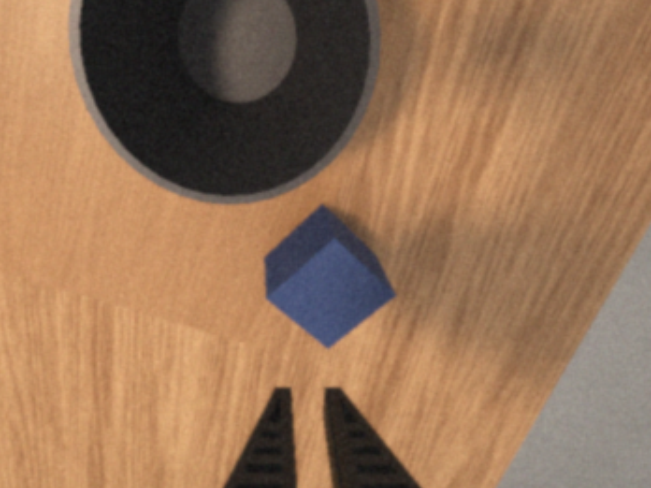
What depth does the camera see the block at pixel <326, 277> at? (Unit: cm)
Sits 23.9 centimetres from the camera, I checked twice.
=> 23.9
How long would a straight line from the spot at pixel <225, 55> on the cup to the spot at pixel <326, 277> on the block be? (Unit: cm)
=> 11.9
